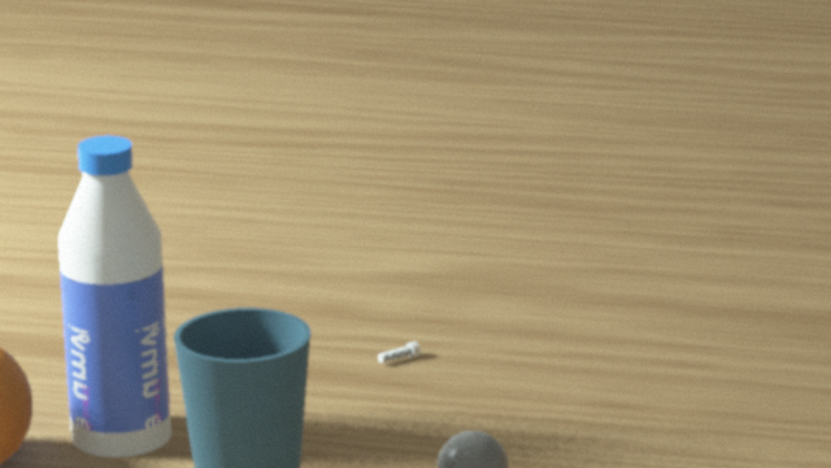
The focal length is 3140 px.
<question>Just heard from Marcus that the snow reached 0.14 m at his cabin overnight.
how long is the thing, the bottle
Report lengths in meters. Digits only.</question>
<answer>0.19</answer>
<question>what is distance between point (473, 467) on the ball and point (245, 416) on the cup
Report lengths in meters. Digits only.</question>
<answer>0.14</answer>
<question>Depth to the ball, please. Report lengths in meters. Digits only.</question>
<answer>1.72</answer>
